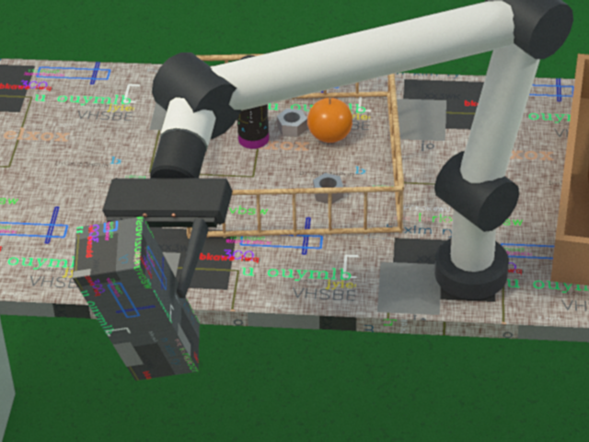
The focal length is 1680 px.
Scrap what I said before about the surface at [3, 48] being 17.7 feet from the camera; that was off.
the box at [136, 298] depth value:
5.7 feet
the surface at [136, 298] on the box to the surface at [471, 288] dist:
1.9 feet
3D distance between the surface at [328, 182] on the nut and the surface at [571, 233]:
1.1 feet
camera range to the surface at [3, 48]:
12.9 feet
